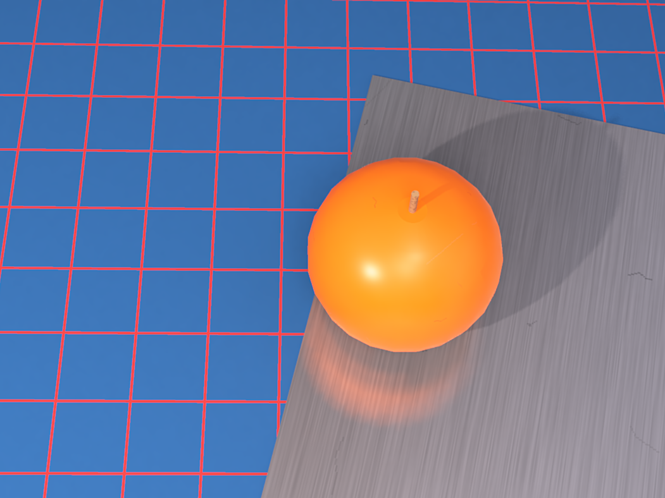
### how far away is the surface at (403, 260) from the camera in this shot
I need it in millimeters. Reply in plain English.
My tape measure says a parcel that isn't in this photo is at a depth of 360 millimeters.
Somewhere near 358 millimeters.

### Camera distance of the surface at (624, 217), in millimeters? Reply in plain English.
Depth: 436 millimeters.

